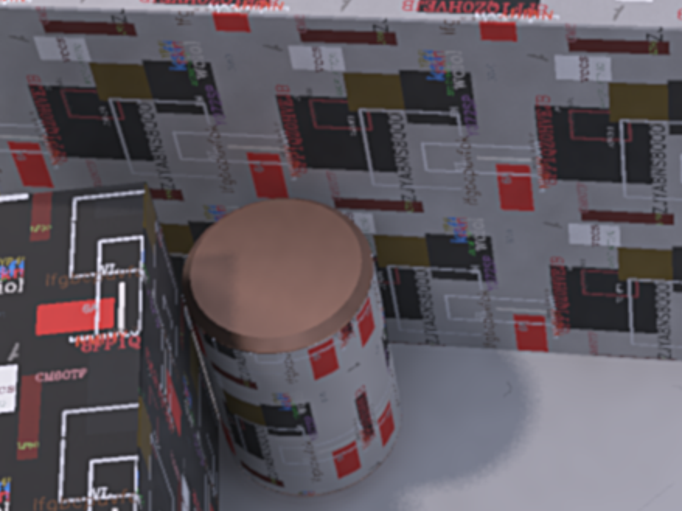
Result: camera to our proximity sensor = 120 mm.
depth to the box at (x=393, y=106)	895 mm.
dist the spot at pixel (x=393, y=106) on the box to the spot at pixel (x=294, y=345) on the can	96 mm.
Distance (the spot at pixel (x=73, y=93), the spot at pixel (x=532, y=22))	186 mm.
